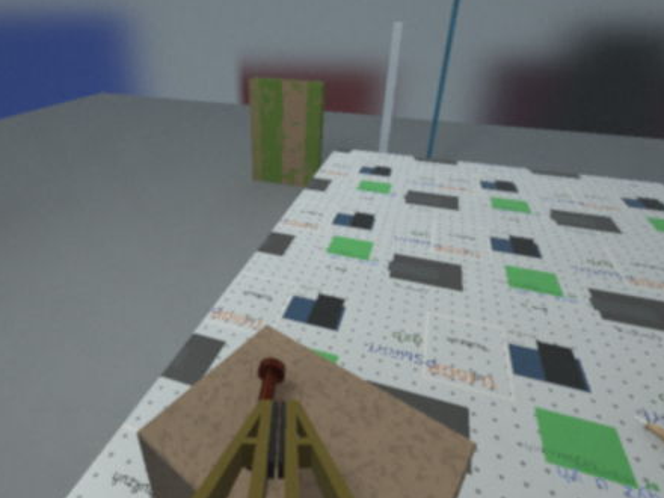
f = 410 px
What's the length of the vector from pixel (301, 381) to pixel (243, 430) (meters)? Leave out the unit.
0.057
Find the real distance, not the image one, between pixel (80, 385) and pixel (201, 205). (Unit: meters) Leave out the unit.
1.364
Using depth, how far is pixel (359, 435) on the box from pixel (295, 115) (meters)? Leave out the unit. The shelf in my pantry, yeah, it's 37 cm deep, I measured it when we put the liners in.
2.566
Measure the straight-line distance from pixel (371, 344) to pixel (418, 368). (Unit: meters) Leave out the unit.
0.034
